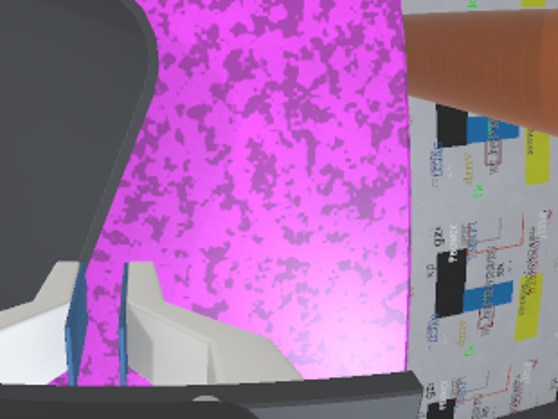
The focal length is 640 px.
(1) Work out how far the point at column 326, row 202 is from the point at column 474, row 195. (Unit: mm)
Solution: 980mm
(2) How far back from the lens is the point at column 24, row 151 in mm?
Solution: 174mm
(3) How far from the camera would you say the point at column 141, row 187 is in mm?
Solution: 187mm
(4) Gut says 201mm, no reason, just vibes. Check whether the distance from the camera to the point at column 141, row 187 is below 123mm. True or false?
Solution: false
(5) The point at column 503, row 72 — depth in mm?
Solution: 430mm
